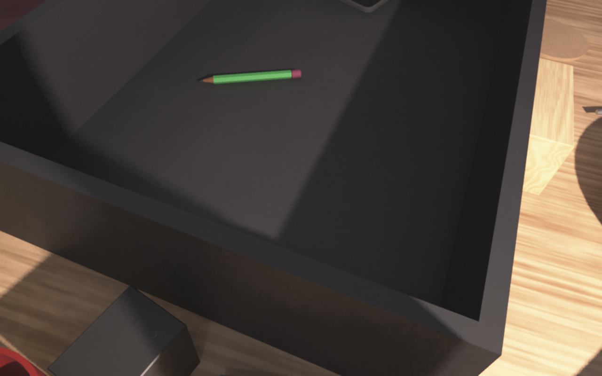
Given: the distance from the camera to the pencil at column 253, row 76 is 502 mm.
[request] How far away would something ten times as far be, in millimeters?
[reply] 5020 mm.
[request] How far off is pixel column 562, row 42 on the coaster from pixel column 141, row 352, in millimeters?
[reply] Around 595 mm.
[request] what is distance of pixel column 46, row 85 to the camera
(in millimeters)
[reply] Around 396 mm.
